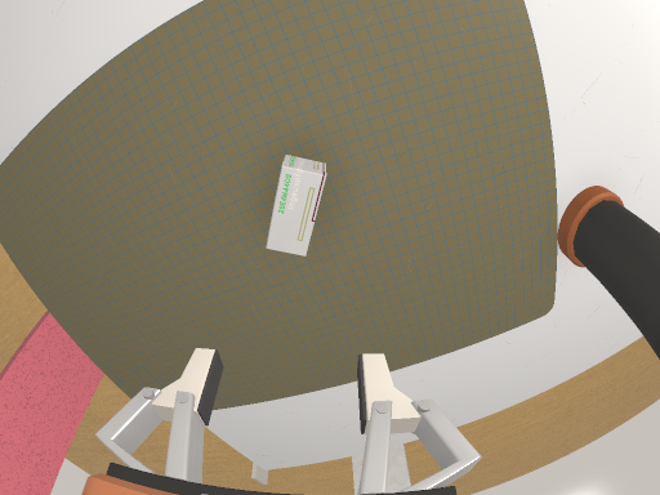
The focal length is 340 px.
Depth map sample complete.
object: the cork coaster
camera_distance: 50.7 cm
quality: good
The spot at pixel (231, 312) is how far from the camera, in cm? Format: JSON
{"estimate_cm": 33.5}
